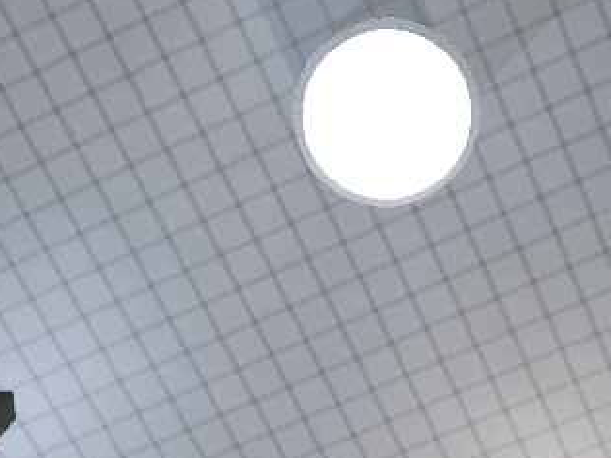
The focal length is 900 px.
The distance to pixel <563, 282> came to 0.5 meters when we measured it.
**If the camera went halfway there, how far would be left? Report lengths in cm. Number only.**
25

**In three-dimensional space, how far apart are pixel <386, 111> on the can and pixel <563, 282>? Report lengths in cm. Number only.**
19.1

